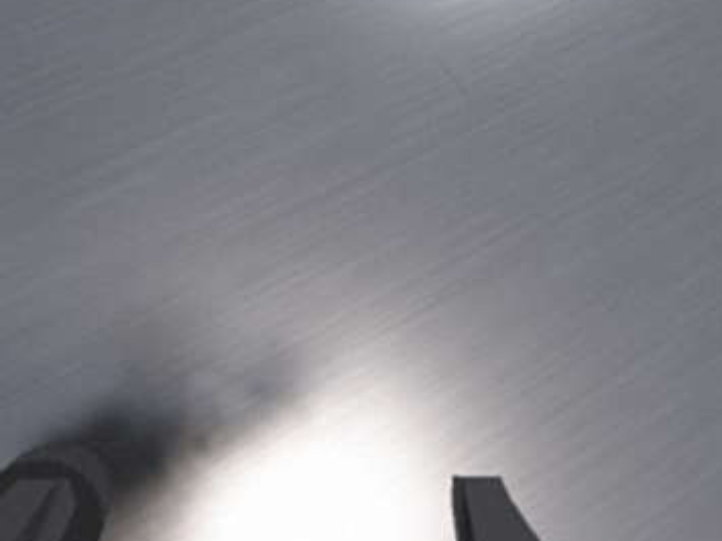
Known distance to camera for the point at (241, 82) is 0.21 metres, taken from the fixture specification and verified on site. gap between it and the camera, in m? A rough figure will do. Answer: 0.21
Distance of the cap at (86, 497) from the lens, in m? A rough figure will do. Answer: 0.17
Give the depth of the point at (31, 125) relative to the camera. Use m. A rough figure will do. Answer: 0.2
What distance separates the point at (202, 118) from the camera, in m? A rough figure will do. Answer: 0.21
